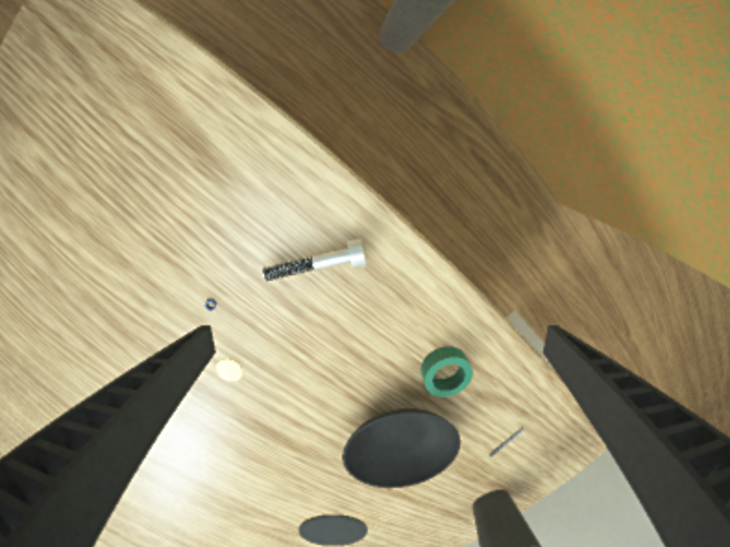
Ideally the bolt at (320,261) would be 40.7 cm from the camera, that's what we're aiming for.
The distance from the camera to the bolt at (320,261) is 27.1 cm.
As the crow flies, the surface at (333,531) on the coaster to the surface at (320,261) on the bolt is 42.3 cm.
